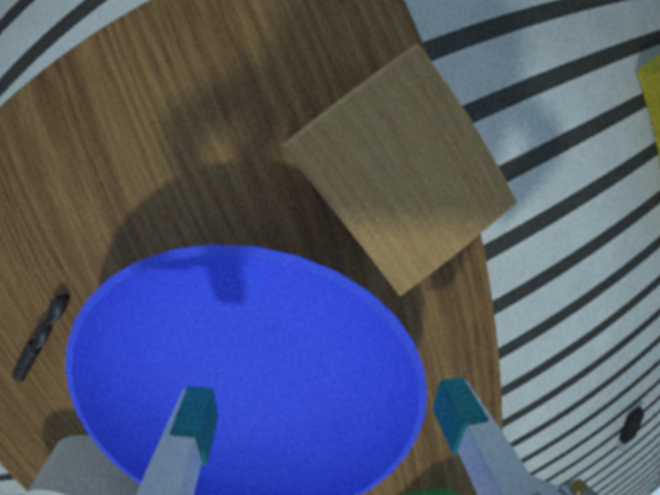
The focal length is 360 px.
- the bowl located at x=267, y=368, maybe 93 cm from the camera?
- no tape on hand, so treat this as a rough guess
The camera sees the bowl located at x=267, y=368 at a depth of 15 cm.
